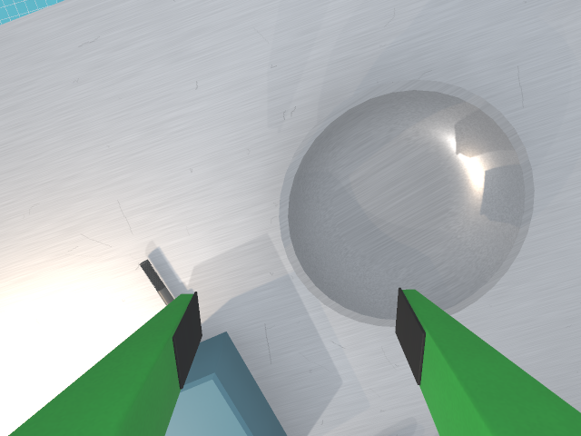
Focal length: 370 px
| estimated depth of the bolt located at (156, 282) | 14.9 cm. |
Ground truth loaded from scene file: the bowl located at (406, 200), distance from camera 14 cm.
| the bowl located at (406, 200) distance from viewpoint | 14 cm. |
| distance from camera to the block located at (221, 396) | 13.3 cm. |
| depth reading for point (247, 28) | 12.8 cm. |
